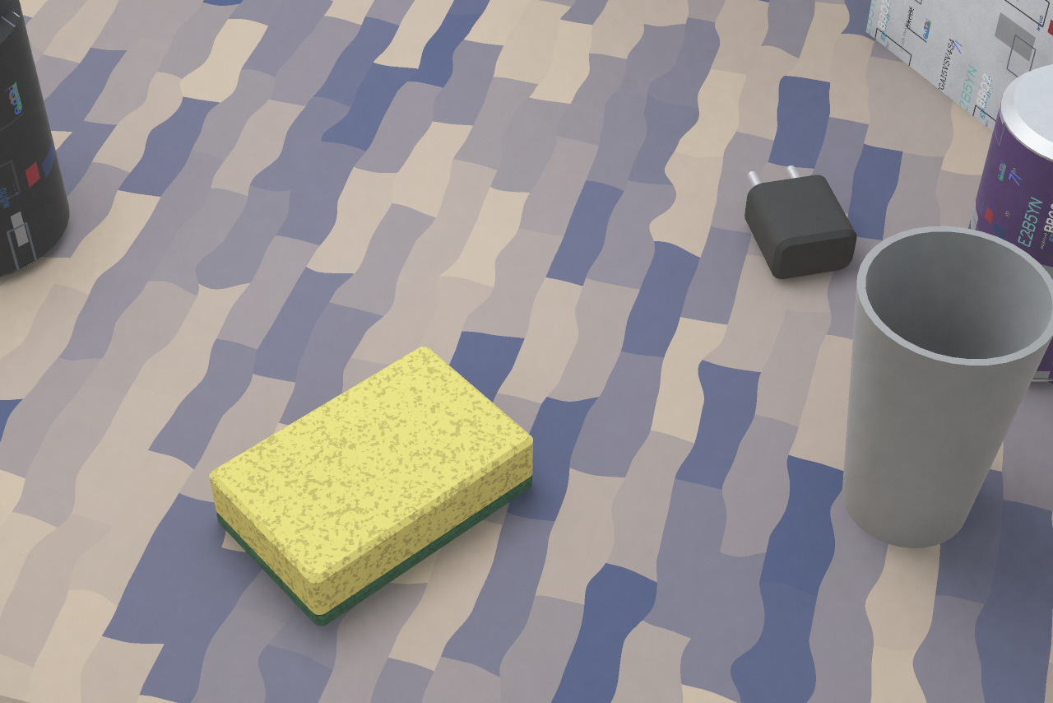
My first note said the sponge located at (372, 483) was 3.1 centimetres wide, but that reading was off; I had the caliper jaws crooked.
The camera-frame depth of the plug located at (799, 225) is 75.2 centimetres.
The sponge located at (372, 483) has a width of 7.3 centimetres.
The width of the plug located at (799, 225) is 4 centimetres.
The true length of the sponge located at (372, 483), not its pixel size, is 11 centimetres.
